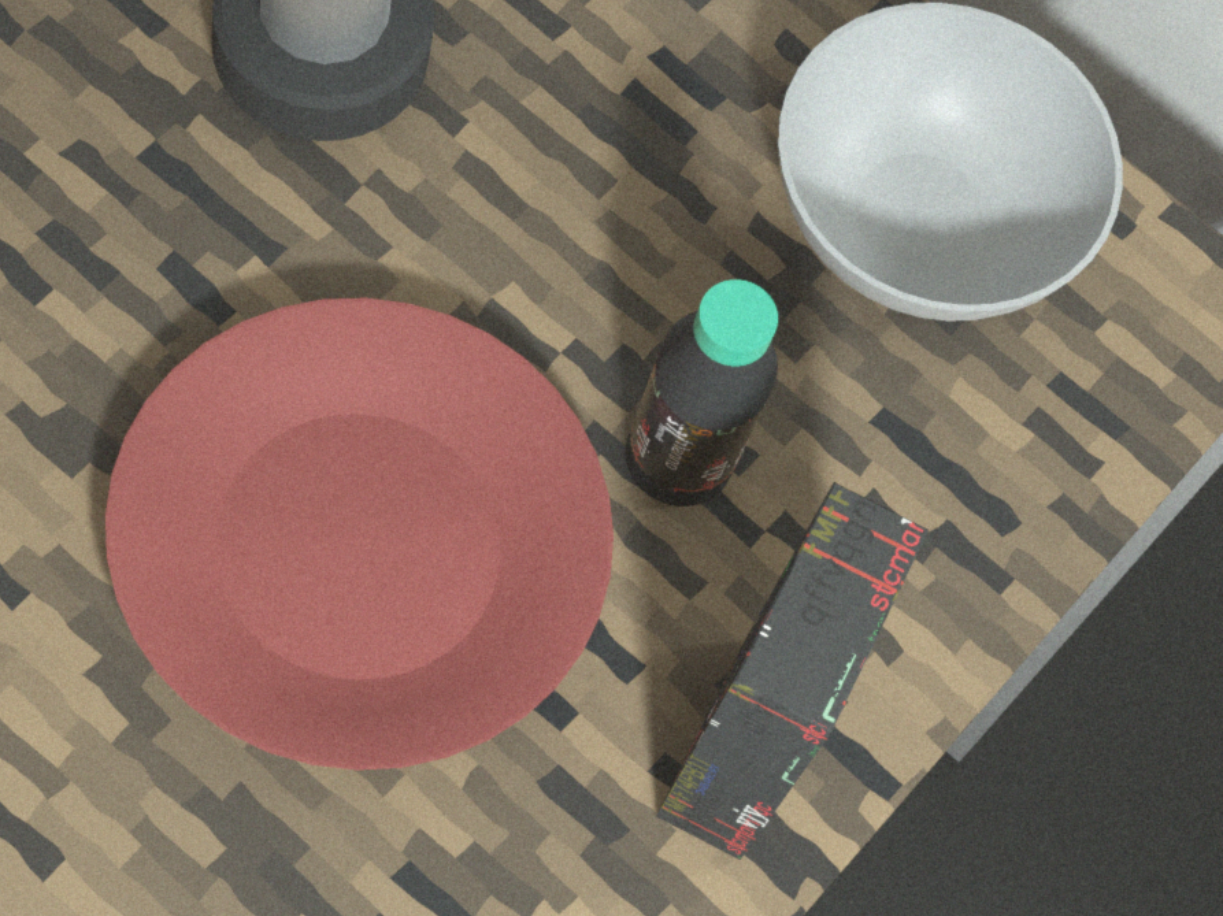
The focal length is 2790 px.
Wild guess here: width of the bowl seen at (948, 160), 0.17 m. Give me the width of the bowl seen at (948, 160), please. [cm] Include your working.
Depth ~ 118.7 cm
Edges: (779, 161), (1120, 161)
Size in pixels = 1120 - 779 = 341 px
True size = depth * size in pixels / focal length = 118.7 * 341 / 2790 = 14.5 cm
